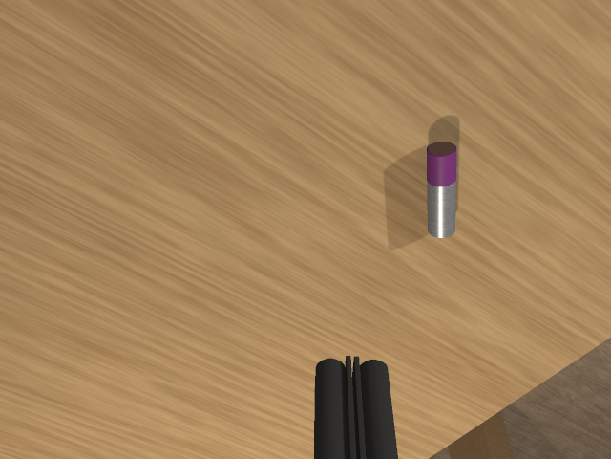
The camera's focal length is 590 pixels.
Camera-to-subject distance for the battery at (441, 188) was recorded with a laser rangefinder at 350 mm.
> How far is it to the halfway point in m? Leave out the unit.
0.175
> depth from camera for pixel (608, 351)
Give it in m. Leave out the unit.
2.048
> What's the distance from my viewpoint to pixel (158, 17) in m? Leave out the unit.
0.307
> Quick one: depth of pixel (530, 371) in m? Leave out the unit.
0.476
